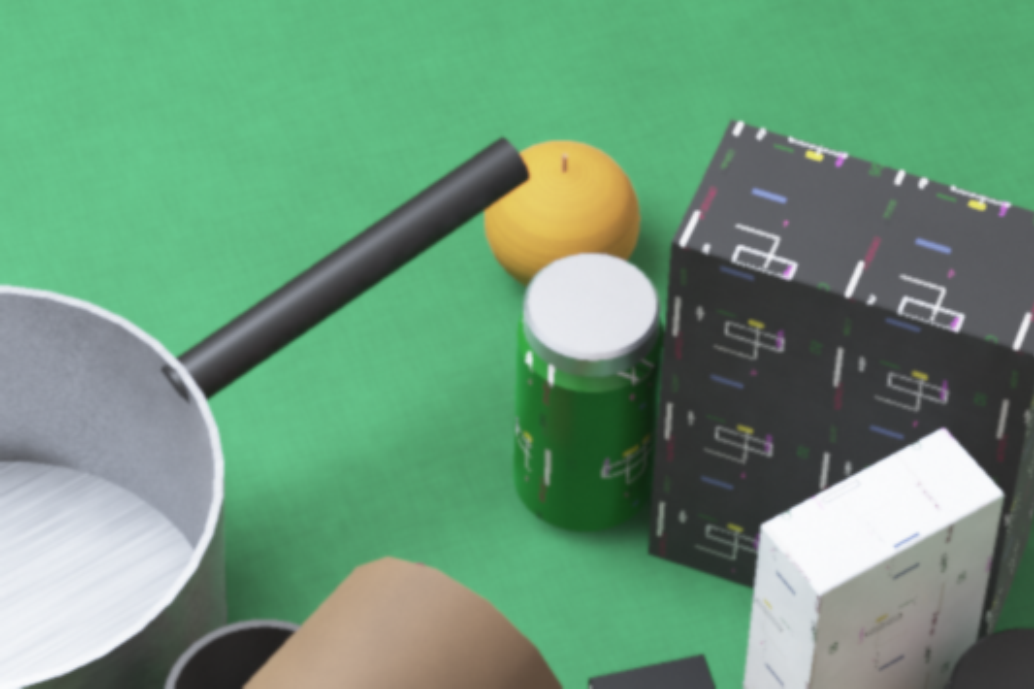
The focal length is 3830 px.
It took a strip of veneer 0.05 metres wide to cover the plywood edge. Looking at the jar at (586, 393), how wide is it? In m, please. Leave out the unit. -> 0.06
